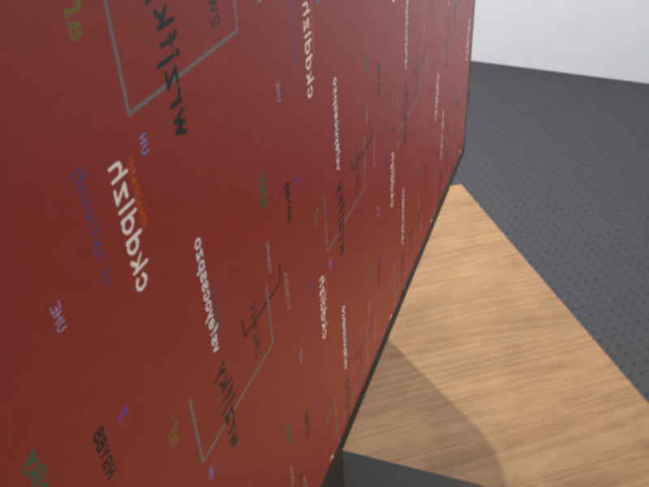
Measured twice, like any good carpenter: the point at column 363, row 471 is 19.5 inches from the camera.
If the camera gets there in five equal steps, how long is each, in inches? 3.9 inches
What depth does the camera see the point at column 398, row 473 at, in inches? Around 19.4 inches
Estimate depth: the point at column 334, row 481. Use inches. Around 14.7 inches
